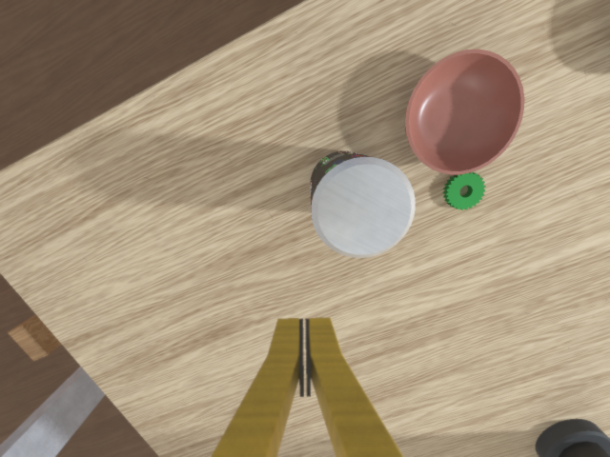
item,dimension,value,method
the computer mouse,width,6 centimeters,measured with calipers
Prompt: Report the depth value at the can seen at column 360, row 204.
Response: 17 centimeters

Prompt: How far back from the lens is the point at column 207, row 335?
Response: 34.7 centimeters

